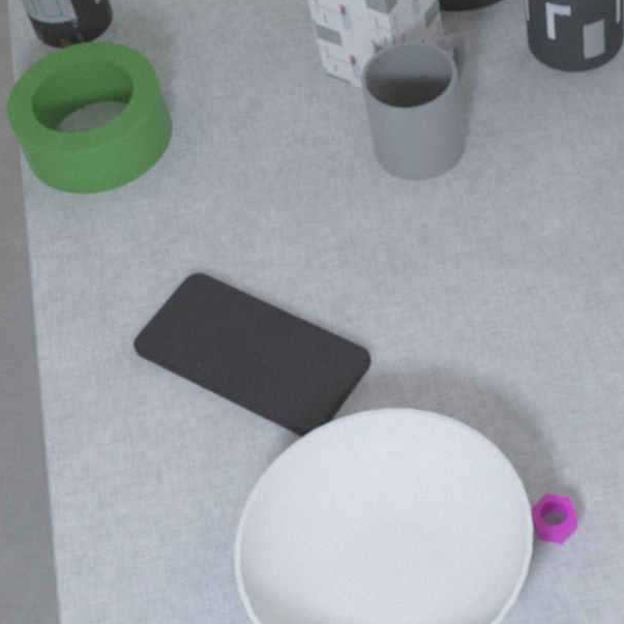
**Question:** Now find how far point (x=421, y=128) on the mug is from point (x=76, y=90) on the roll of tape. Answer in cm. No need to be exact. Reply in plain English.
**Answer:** It's about 29 cm.

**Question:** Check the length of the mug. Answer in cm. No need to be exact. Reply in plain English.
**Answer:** Around 10 cm long.

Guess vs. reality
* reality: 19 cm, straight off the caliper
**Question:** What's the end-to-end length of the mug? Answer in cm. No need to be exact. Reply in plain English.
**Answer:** The answer is 19 cm.

